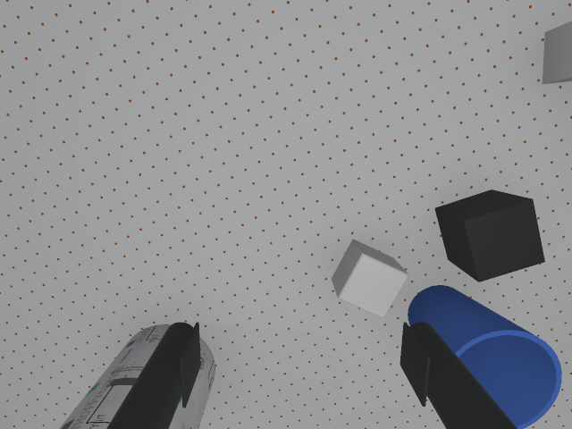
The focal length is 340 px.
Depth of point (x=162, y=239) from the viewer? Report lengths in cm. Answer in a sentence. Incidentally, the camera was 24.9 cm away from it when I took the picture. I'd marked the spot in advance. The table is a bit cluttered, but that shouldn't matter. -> The stated value is 24.9 cm.
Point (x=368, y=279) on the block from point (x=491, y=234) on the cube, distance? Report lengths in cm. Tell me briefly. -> 7.8 cm
